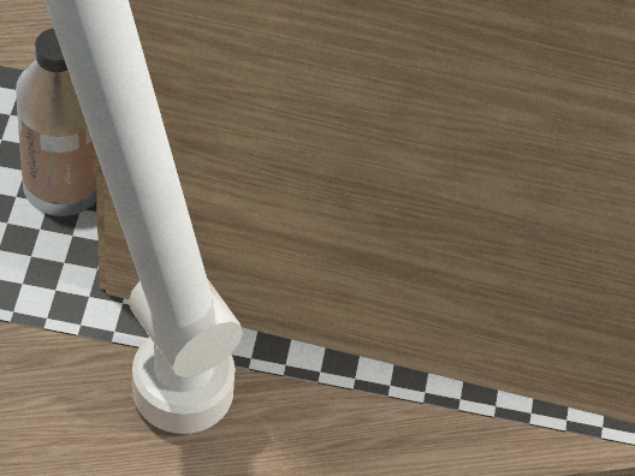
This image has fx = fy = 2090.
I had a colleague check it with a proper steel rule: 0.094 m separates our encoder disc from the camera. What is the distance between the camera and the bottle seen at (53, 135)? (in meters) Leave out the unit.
1.49
